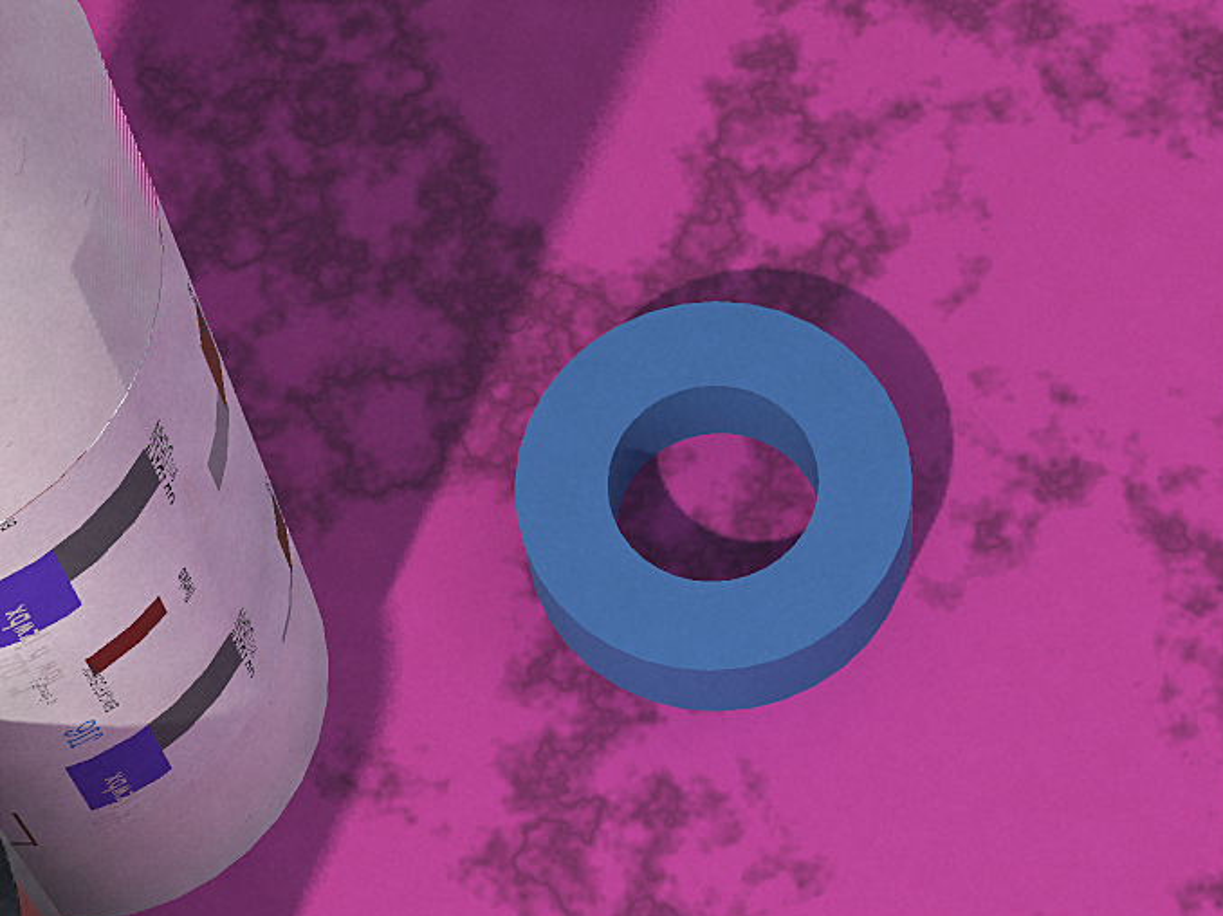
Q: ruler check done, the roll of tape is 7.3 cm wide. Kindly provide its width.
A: 7.3 cm
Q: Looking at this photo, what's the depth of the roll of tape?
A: 78.3 cm
